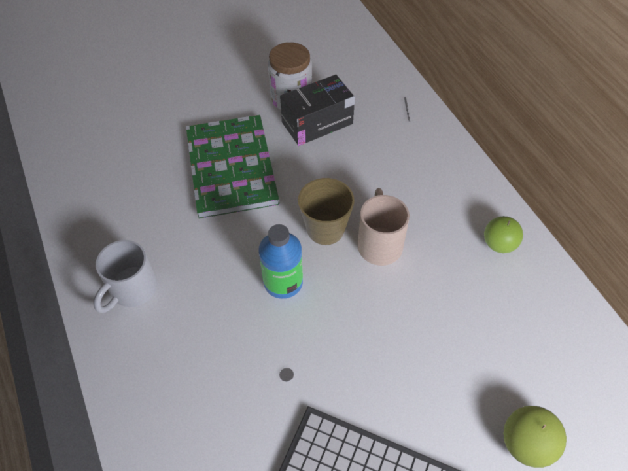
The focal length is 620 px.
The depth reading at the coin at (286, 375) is 35.9 inches.
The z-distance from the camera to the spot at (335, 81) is 45.6 inches.
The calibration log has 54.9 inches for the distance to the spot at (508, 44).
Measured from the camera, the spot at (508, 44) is 54.9 inches away.
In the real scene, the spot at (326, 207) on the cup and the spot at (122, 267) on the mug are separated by 13.7 inches, point to point.
